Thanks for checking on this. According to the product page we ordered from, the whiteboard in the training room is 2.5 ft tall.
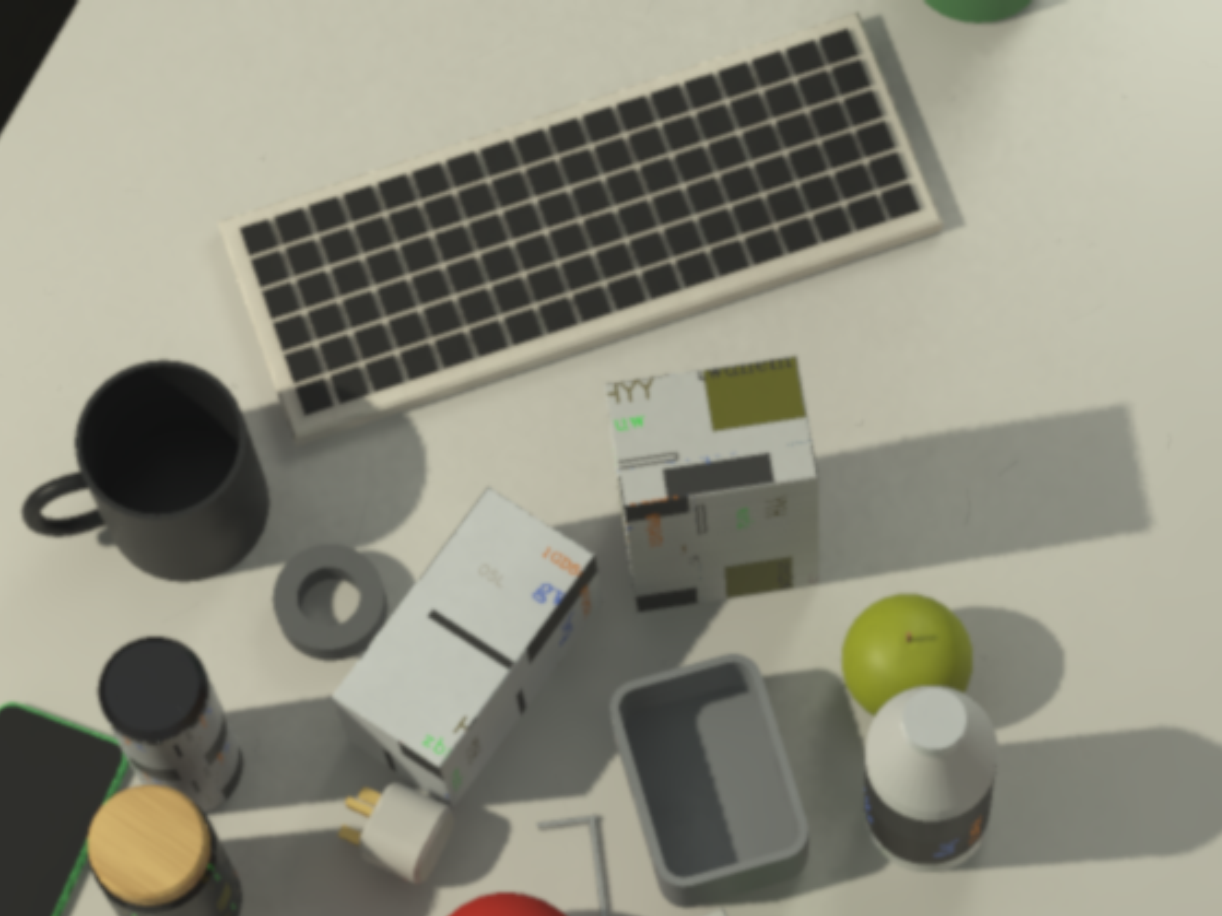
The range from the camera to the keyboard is 7 ft.
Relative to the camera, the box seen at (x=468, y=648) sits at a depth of 7 ft.
